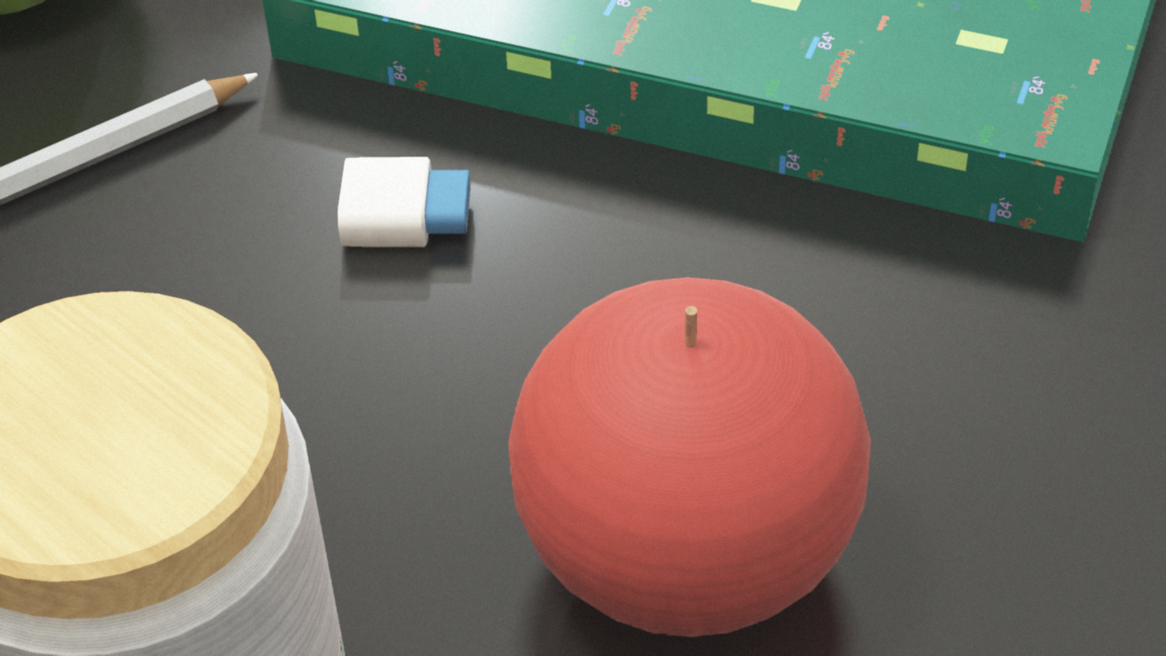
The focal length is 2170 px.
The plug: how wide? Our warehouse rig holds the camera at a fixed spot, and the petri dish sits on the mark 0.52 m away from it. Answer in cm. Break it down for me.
Depth ≈ 57.6 cm
Edges: (339, 201), (469, 201)
Span in the image = 469 − 339 = 130 px
Physical span = depth × span in the image ÷ focal length = 57.6 × 130 ÷ 2170 = 3.5 cm
